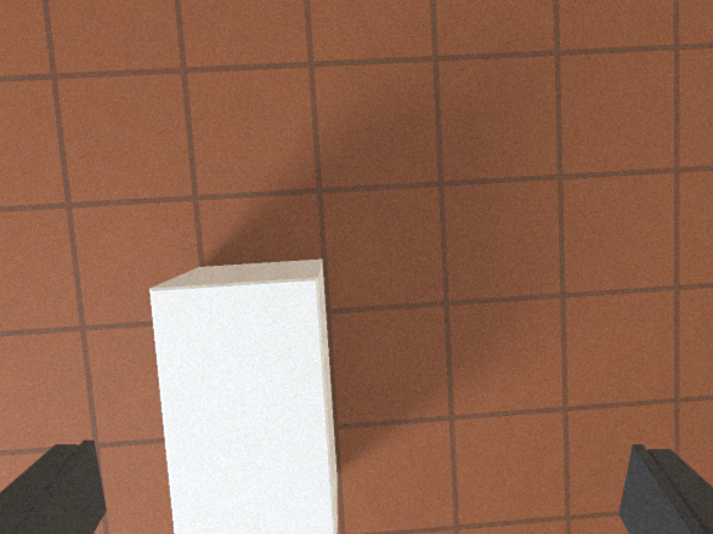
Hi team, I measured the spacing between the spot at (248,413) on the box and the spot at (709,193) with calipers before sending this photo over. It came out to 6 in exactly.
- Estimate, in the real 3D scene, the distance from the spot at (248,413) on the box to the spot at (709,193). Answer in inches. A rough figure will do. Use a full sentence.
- The straight-line distance between the spot at (248,413) on the box and the spot at (709,193) is 6 in.
